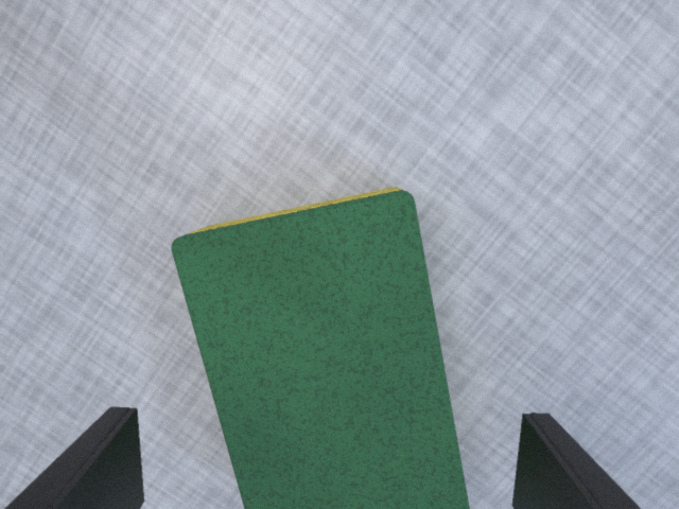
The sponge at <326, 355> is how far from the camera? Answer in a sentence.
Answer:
The camera sees the sponge at <326, 355> at a depth of 131 millimetres.
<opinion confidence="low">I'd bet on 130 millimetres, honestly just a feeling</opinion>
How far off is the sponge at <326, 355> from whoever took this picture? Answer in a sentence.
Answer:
The distance from the camera to the sponge at <326, 355> is 131 millimetres.
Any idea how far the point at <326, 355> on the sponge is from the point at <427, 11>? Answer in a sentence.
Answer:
The straight-line distance between the point at <326, 355> on the sponge and the point at <427, 11> is 110 millimetres.
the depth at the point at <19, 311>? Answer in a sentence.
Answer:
The range from the camera to the point at <19, 311> is 162 millimetres.
